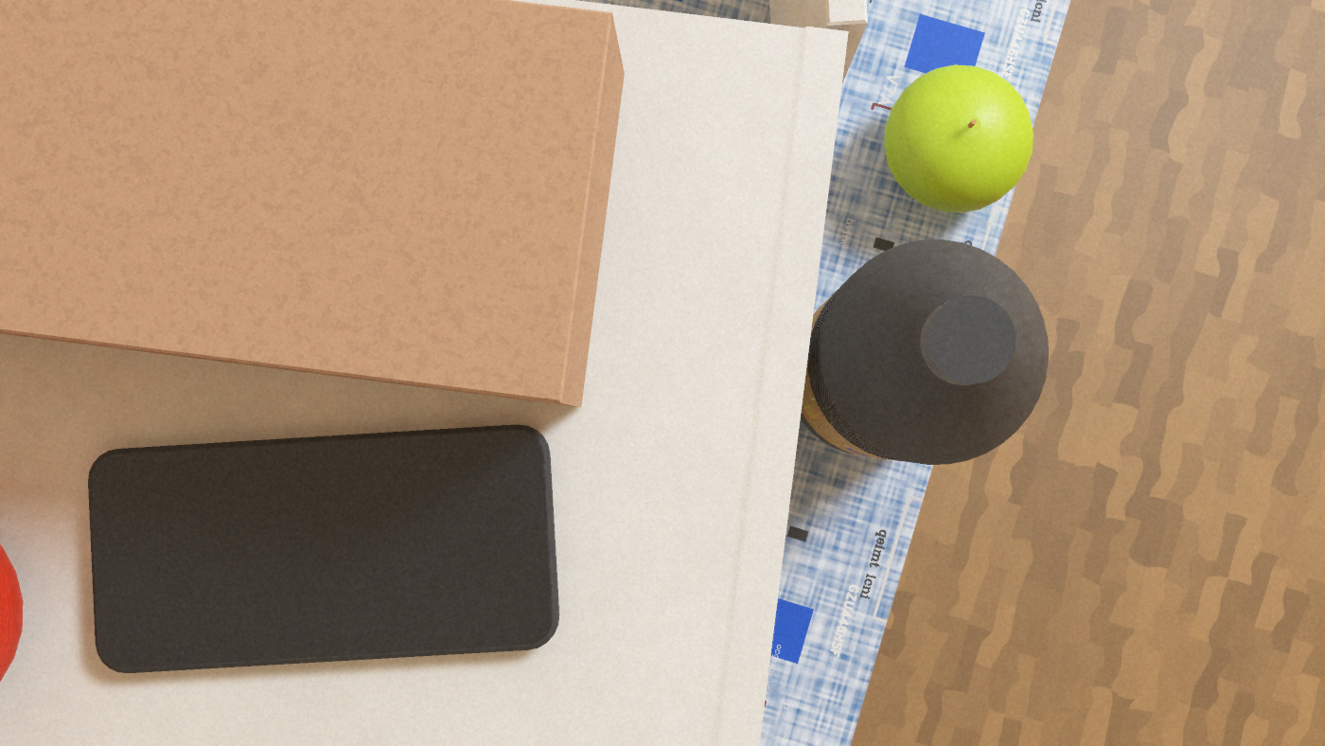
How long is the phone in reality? Approximately 16 centimeters.
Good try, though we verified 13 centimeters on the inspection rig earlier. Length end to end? 13 centimeters.
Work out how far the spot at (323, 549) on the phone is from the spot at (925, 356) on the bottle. Approximately 18 centimeters.
